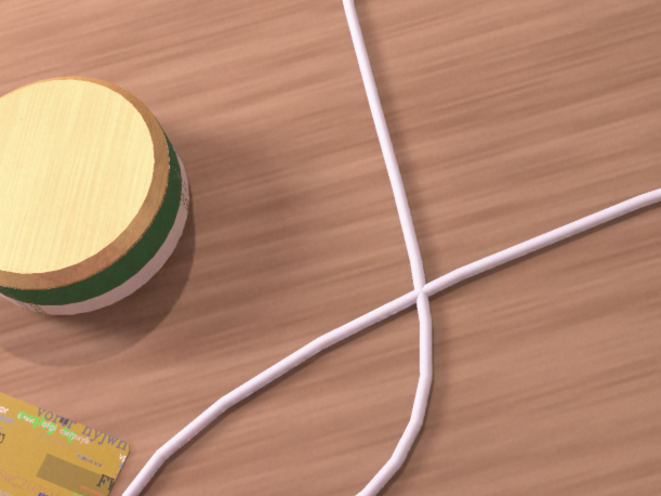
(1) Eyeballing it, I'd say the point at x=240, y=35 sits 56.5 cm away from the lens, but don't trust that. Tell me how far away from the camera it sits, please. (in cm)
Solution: 44.4
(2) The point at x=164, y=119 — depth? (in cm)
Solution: 43.3
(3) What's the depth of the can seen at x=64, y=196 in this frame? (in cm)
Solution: 38.5
